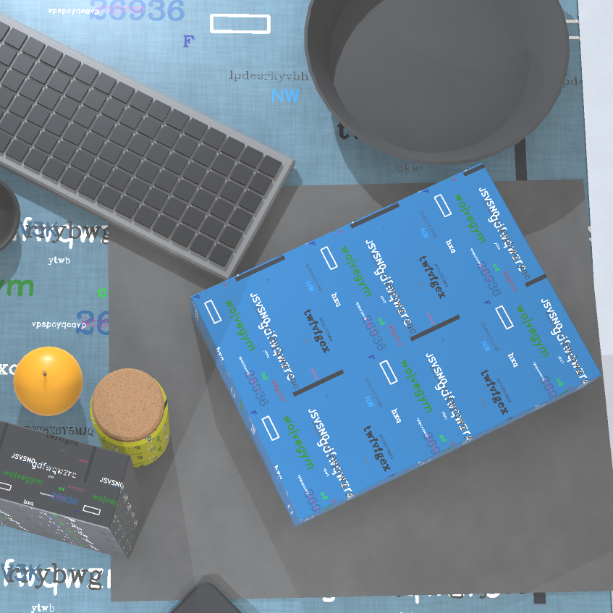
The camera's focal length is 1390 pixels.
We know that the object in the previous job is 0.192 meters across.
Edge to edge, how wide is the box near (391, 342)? 0.285 meters
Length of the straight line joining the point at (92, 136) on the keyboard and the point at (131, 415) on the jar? 0.309 meters
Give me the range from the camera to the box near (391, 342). 1.17 meters
